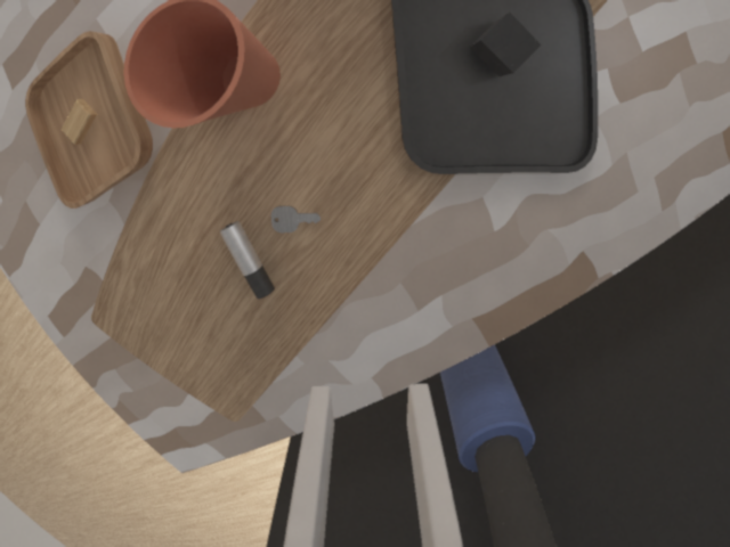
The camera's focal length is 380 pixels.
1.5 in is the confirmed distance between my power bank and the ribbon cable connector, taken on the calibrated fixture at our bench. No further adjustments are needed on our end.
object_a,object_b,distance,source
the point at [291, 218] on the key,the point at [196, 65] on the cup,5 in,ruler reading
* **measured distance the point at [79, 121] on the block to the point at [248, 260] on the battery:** 7 in
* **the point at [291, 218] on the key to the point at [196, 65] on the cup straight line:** 5 in
